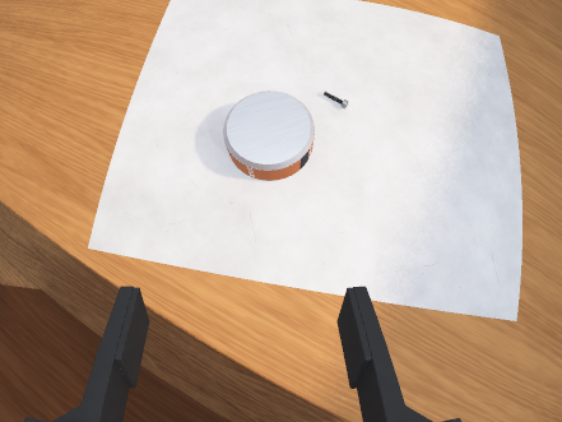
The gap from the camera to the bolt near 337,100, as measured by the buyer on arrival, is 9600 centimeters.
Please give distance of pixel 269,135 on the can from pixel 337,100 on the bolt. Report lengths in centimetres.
Close to 9.4 centimeters.
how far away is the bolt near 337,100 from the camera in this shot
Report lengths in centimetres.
Roughly 36.5 centimeters. The 9600 centimeters figure must have the wrong number or unit.
